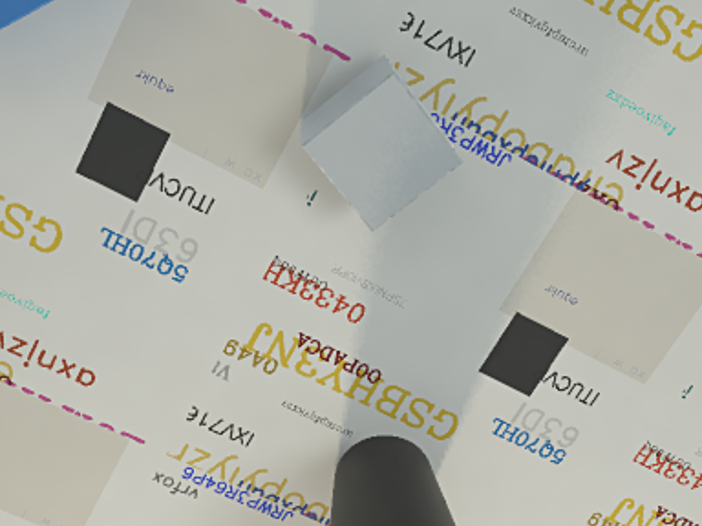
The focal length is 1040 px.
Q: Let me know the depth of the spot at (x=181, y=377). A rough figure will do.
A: ~46 centimetres
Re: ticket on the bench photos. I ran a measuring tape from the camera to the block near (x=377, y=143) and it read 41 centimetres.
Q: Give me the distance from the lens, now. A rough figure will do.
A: 41 centimetres
